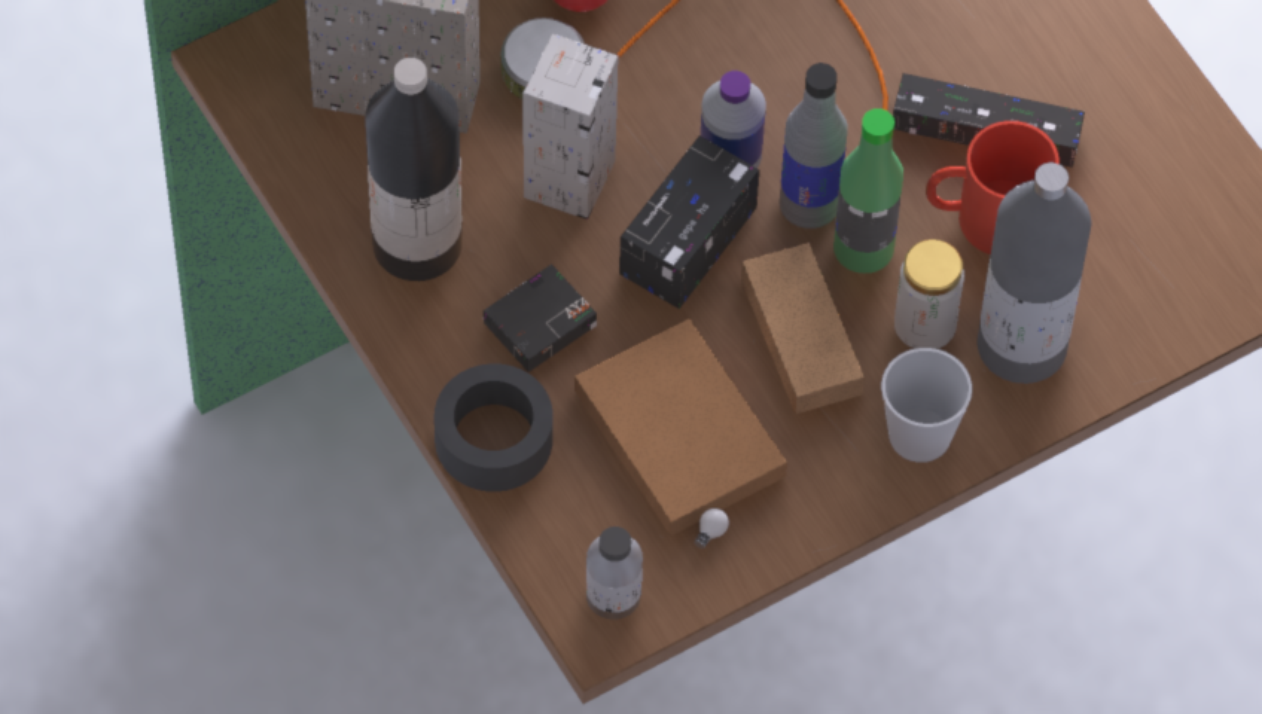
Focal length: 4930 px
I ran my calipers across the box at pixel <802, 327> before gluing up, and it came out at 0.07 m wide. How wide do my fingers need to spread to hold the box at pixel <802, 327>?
0.07 m

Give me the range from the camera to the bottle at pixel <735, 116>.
4.52 m

